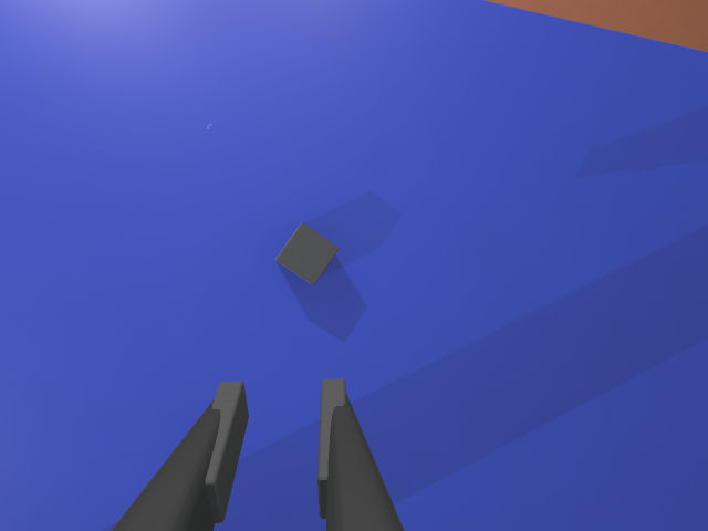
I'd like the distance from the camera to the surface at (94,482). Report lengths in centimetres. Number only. 22.8
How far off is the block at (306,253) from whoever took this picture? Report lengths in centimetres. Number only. 22.7
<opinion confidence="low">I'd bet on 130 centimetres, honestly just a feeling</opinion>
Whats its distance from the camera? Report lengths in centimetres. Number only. 22.7
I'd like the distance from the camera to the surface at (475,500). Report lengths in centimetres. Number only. 27.8
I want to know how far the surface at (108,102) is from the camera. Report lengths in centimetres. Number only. 22.8
